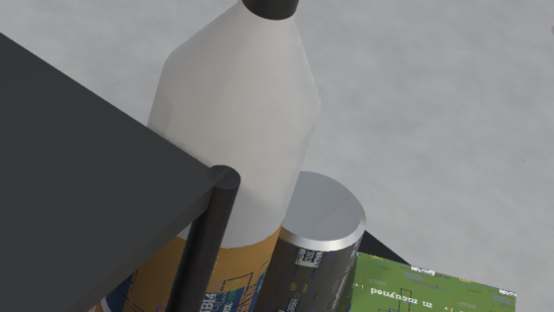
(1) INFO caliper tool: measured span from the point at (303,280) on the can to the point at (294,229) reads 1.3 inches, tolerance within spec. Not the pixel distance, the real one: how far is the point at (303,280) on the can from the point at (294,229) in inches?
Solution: 1.3 inches
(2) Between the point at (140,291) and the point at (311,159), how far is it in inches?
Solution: 65.7 inches
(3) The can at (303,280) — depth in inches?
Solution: 59.5 inches
